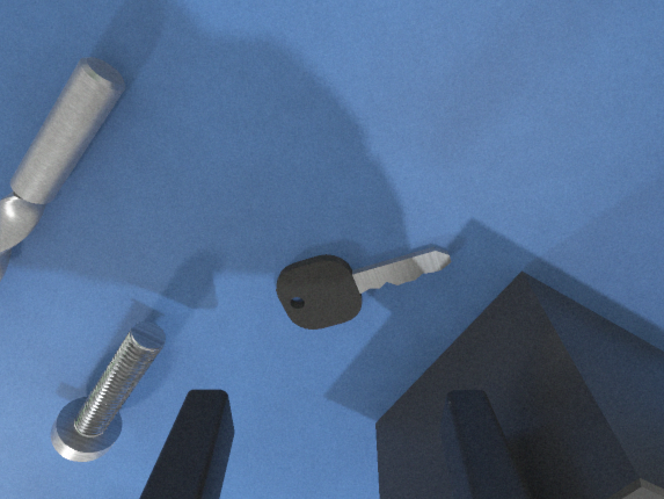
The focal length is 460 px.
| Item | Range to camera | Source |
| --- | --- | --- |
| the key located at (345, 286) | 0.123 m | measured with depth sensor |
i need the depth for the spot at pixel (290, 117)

0.104 m.

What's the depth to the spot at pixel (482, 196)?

0.112 m.

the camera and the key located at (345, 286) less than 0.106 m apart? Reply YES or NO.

NO.

